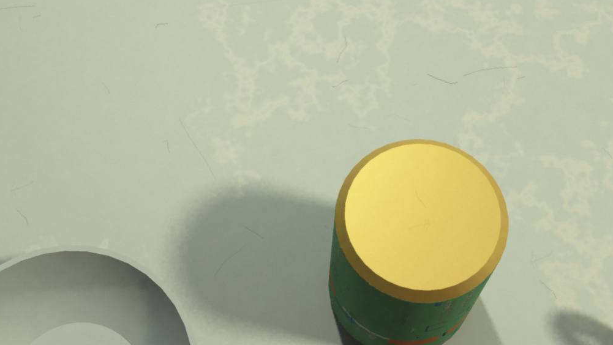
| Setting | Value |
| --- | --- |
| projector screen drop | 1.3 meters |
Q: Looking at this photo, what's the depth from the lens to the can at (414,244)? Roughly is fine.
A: 0.44 meters
